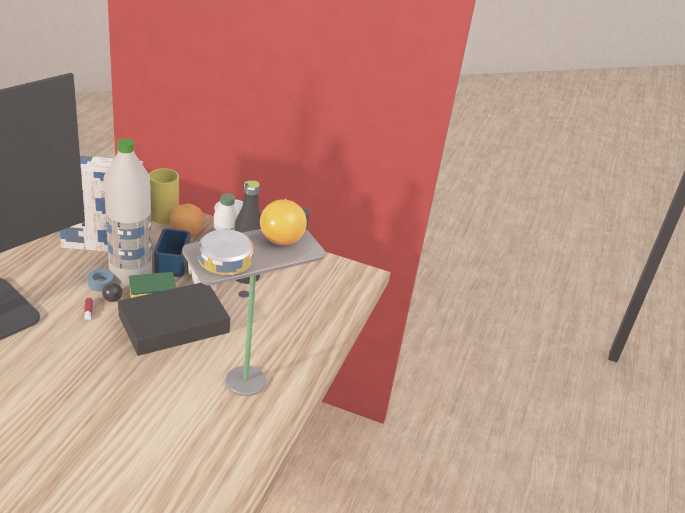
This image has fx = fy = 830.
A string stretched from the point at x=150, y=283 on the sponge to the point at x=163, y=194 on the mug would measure 0.3 m.
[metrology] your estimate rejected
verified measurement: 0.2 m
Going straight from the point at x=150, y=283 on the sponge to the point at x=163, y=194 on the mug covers 0.2 m.
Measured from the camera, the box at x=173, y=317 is 1.2 m away.
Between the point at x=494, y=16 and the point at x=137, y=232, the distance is 2.6 m.
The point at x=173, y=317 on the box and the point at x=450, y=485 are 0.9 m apart.
